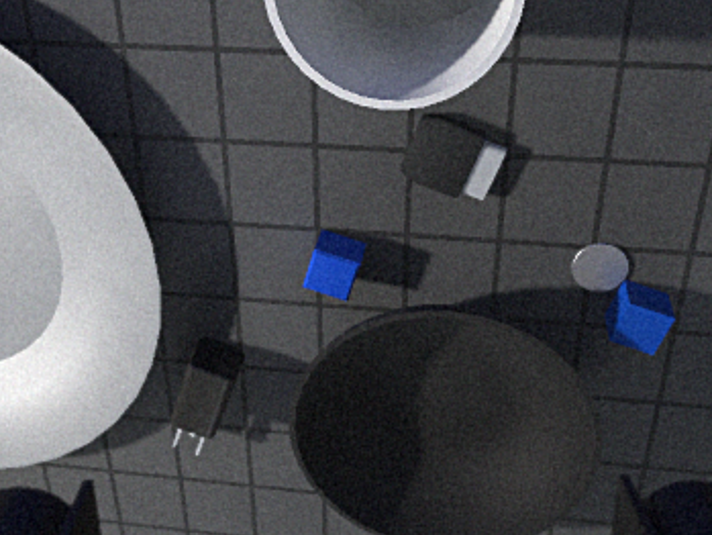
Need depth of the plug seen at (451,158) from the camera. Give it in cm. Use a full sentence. Along the camera's viewing axis, the plug seen at (451,158) is 38.1cm out.
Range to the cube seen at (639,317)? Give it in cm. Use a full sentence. The camera sees the cube seen at (639,317) at a depth of 39.4cm.
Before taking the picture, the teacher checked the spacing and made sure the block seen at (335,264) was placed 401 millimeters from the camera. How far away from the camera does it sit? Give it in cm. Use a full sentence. The depth at the block seen at (335,264) is 40.1cm.
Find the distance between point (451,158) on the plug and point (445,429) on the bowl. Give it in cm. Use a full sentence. Measured point to point, point (451,158) on the plug and point (445,429) on the bowl are 15.2cm apart.
